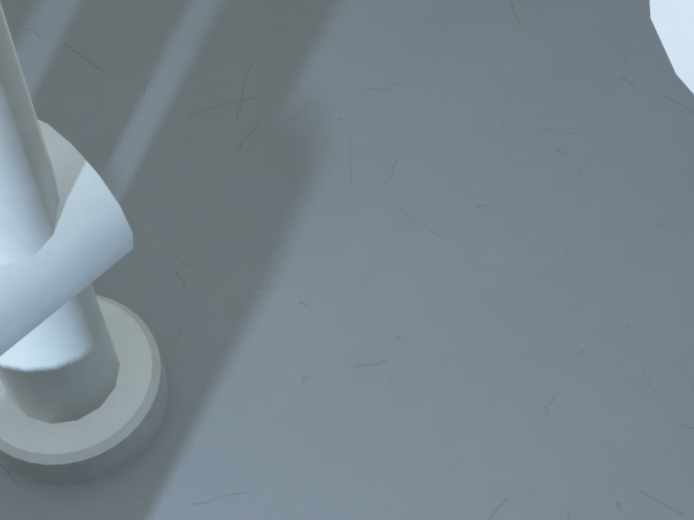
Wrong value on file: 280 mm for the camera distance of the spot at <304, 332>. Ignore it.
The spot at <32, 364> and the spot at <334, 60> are 318 mm apart.
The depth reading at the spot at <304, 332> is 788 mm.
